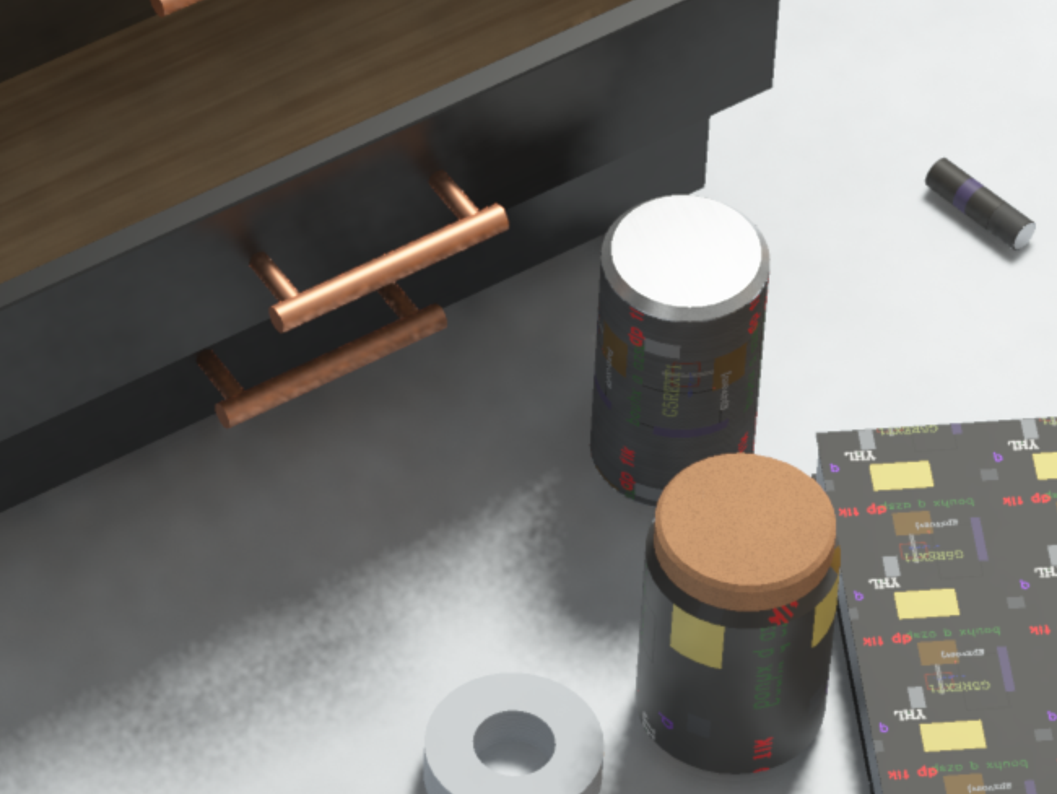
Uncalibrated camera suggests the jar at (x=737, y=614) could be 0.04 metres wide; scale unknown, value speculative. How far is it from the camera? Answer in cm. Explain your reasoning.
True size ~ 7.3 cm
Opposite edges: (641, 607), (834, 620)
Size in the image = sqrt((834 - 641)**2 + (620 - 607)**2) = 193 px
Focal length ~ 6970 px
Depth = focal length * true size / size in the image = 6970 * 7.3 / 193 = 263.6 cm
